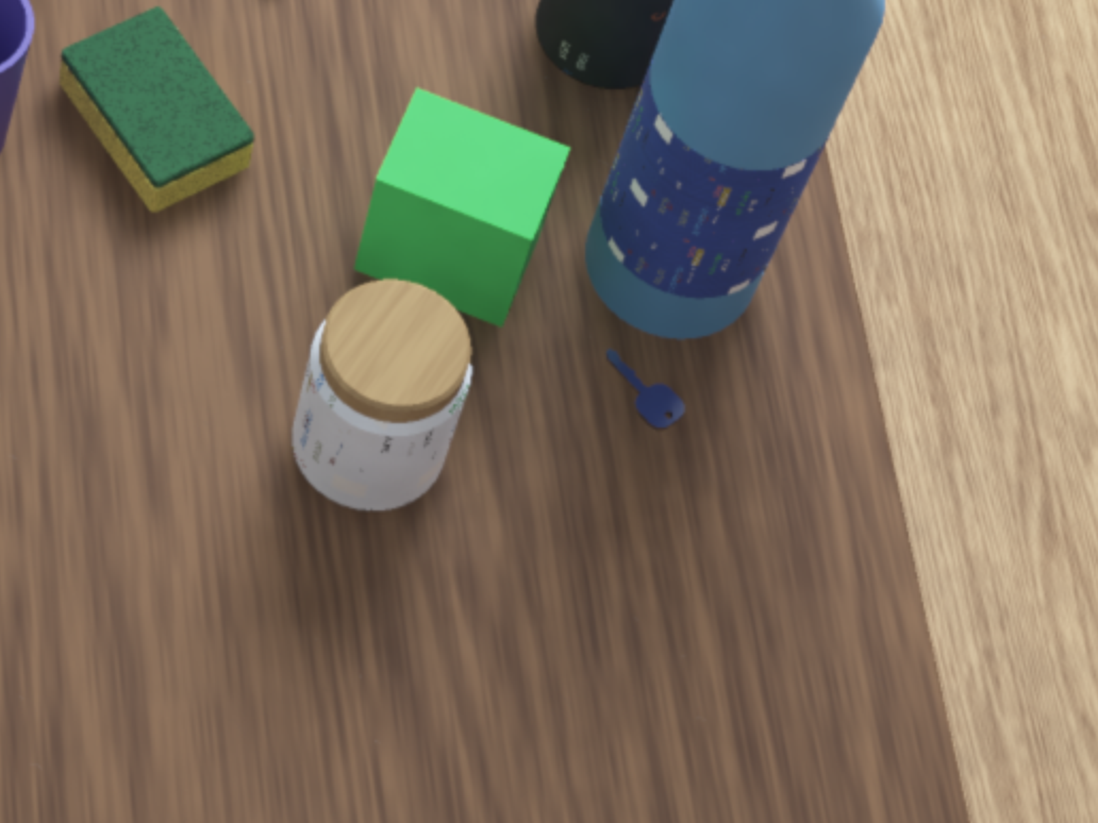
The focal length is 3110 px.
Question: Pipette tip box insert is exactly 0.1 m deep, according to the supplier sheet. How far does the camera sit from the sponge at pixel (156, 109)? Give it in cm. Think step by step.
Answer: Physical size ≈ 9.0 cm
Edge pixels: (103, 33), (210, 184)
Apparent size = √((210 - 103)² + (184 - 33)²) = 185 px
Depth = focal length × physical size / apparent size = 3110 × 9.0 / 185 = 151.3 cm
